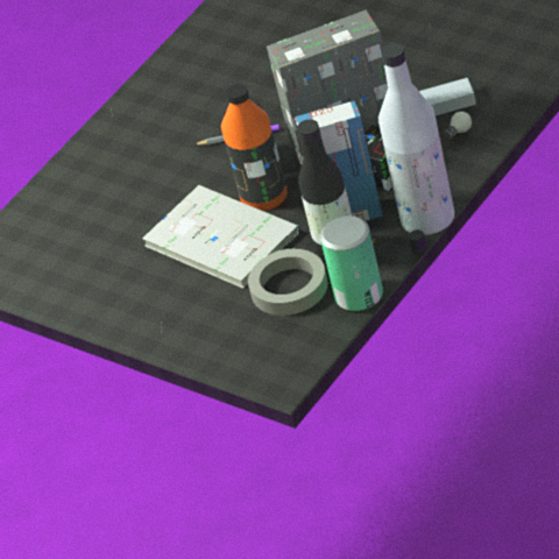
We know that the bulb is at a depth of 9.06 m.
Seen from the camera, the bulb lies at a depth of 9.06 m.
